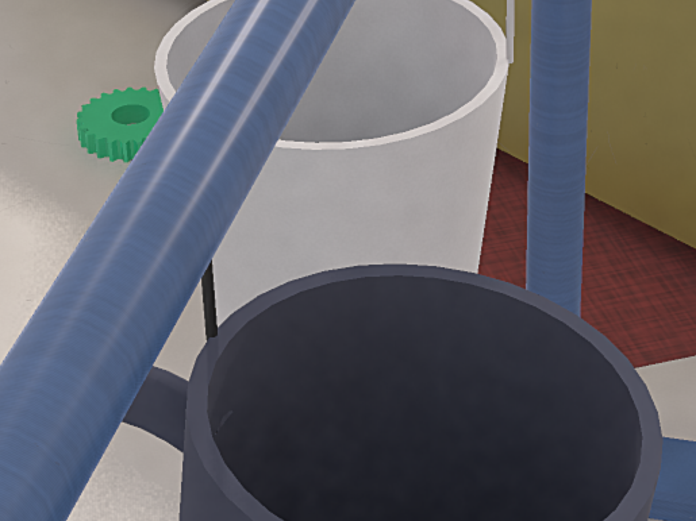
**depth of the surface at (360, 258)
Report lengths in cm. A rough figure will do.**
55

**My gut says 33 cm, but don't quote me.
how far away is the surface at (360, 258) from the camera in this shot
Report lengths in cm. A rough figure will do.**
55

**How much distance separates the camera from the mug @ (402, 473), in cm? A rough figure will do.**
38

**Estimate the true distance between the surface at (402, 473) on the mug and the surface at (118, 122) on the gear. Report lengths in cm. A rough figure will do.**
54

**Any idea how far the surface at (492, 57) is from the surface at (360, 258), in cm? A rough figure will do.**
6

